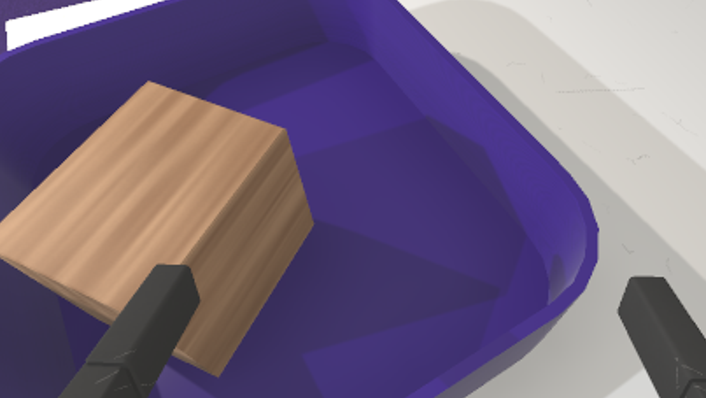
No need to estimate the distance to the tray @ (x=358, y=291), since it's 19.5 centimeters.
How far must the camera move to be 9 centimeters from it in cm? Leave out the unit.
10.5
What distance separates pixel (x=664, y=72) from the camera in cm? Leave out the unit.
25.9
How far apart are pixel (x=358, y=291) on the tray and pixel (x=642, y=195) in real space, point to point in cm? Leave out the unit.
14.6
